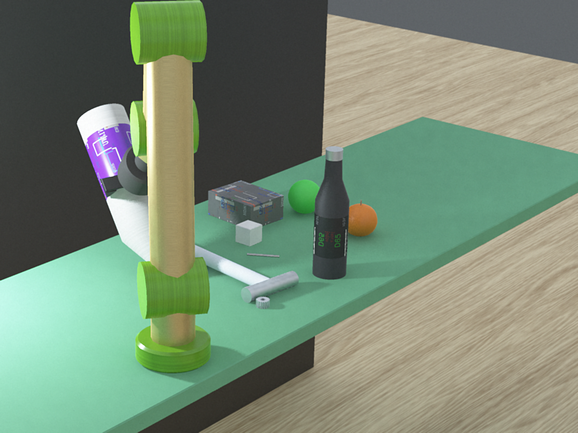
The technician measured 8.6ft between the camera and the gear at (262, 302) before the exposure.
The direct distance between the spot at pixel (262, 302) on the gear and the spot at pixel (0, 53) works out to 2.9ft.
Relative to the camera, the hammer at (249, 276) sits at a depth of 8.9ft.
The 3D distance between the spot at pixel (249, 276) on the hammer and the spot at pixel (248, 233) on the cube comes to 0.7ft.
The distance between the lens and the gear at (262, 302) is 8.6ft.
